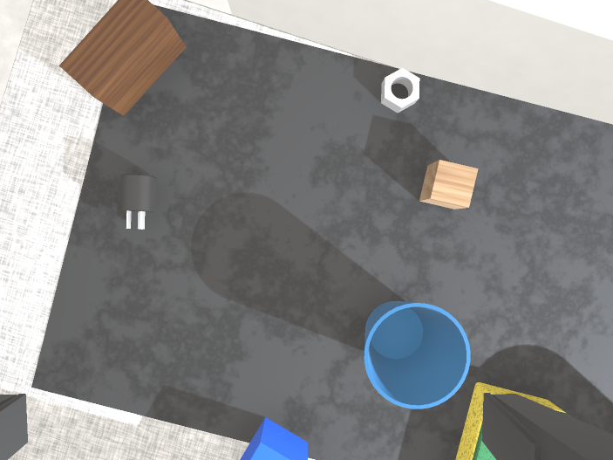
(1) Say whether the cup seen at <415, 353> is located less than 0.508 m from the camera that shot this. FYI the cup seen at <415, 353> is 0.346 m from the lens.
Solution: Yes
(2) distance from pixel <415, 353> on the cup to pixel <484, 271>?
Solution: Approx. 0.093 m
